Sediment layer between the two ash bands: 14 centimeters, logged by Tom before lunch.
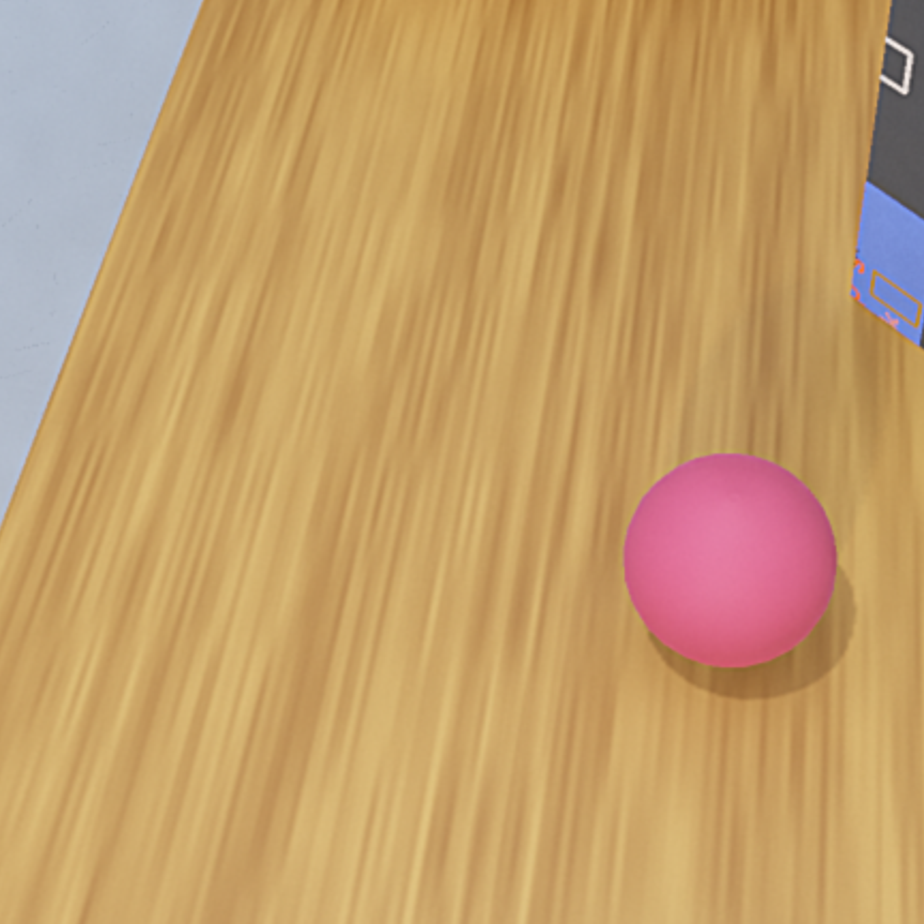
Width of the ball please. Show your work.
Distance from the camera ≈ 31.9 cm
Opposite edges: (625, 560), (837, 560)
Size in pixels = 837 - 625 = 212 px
Focal length ≈ 1760 px
Physical size = distance from the camera · size in pixels / focal length = 31.9 · 212 / 1760 = 3.8 cm
